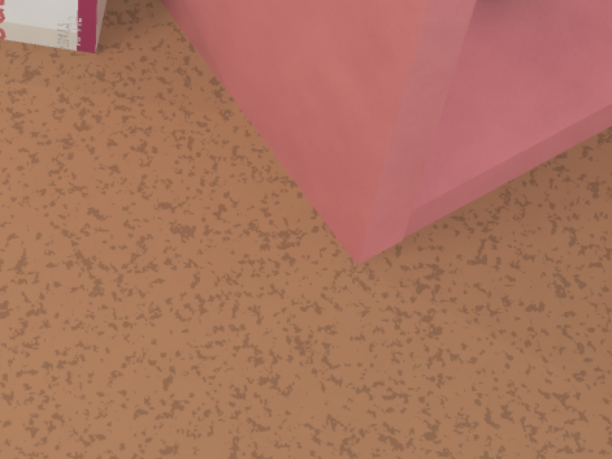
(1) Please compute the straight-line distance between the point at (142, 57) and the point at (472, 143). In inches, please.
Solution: approx. 4.3 inches
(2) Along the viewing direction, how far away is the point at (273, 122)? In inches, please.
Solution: approx. 23.7 inches
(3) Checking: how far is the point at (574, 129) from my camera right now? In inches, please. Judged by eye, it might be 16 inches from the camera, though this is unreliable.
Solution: approx. 24.2 inches
